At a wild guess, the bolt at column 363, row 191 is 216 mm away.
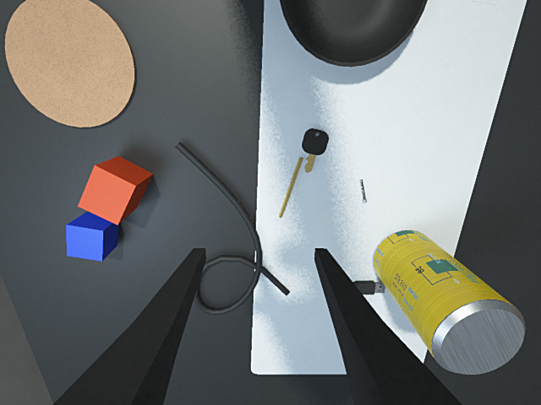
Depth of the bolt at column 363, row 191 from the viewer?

Approximately 290 mm.

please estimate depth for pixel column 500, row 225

Maybe 315 mm.

